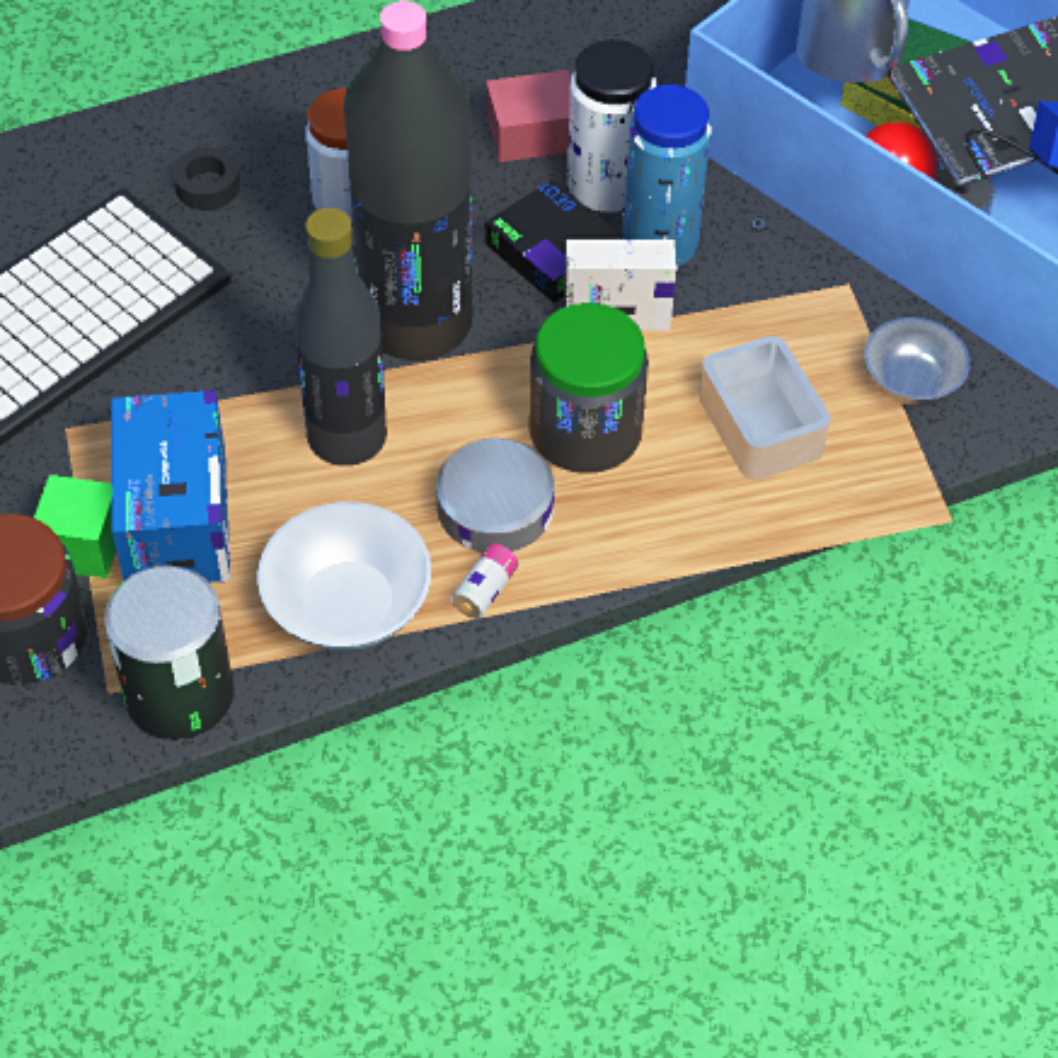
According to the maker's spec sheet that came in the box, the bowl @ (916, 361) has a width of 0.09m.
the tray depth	2.07m.
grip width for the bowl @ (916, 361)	0.09m.
